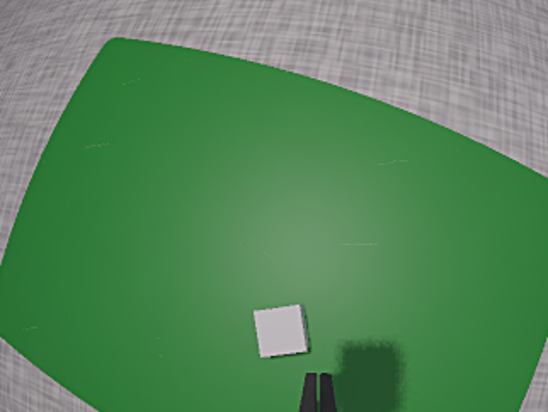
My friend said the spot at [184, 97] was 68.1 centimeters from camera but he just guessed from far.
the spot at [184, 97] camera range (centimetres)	35.1
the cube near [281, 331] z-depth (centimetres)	25
